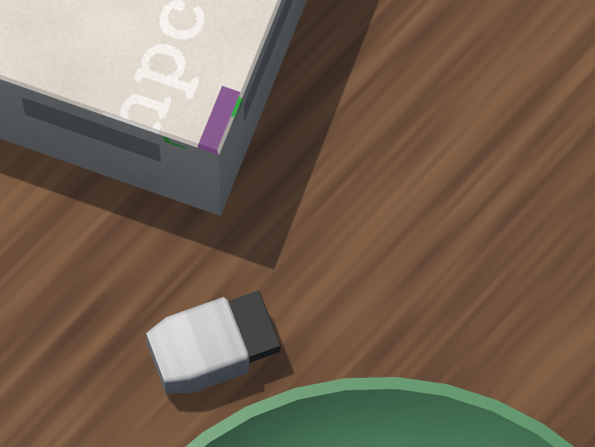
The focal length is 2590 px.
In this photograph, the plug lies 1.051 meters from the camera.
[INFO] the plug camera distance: 1.051 meters.
